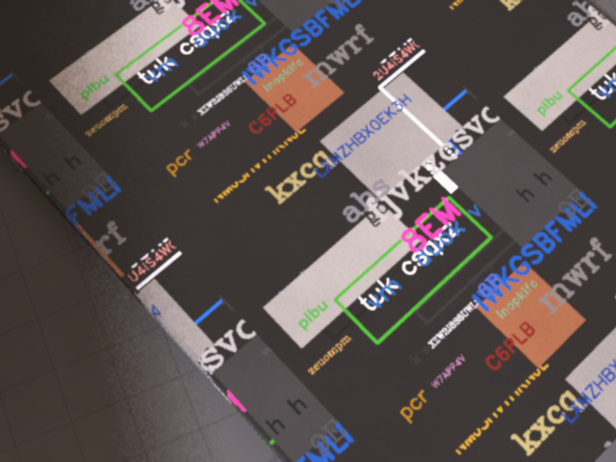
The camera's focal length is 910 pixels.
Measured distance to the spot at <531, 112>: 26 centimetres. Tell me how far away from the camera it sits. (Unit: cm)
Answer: 26 centimetres
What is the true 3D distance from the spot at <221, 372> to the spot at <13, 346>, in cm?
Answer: approximately 6.3 centimetres
